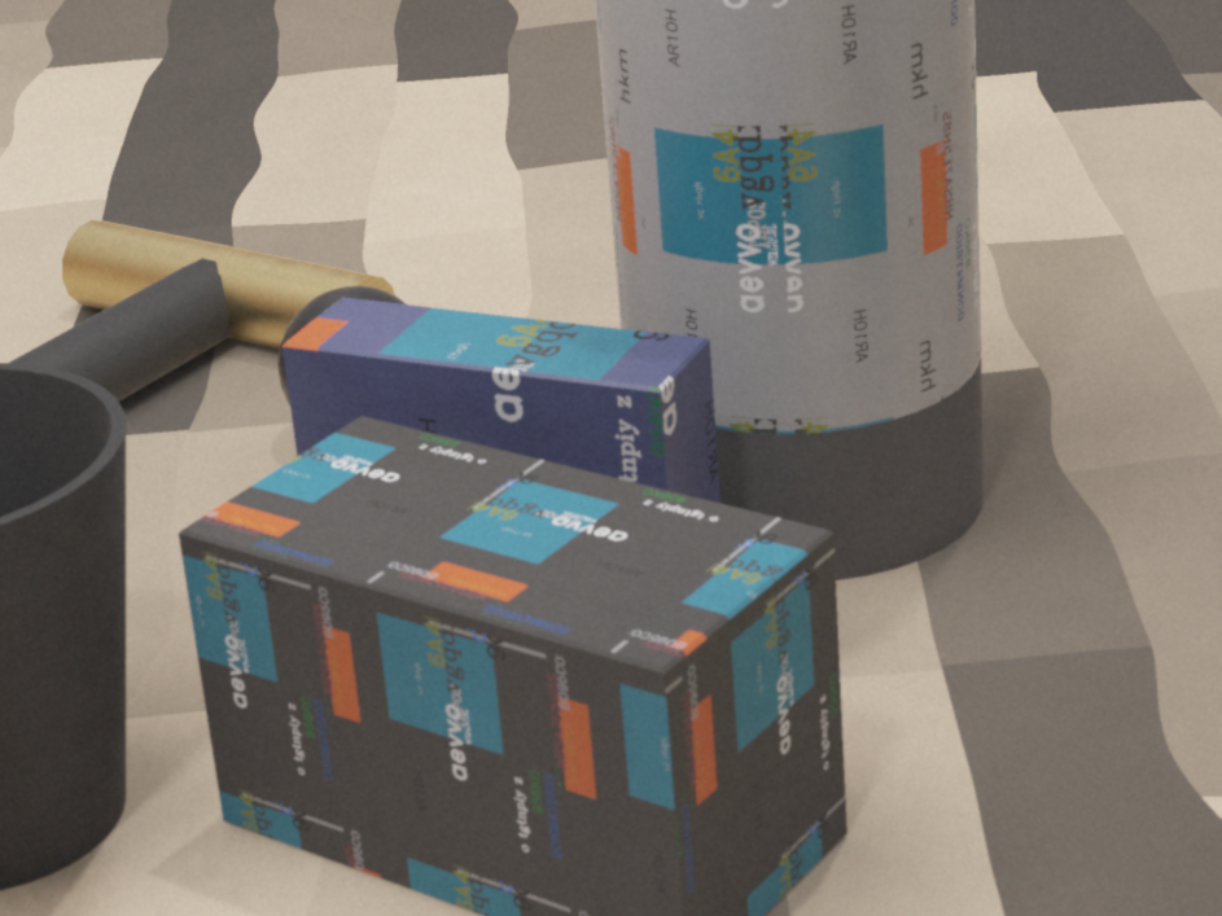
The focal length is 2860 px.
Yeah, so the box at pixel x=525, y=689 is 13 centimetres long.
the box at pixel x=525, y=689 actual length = 13 centimetres
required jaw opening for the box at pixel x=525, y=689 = 8.7 centimetres
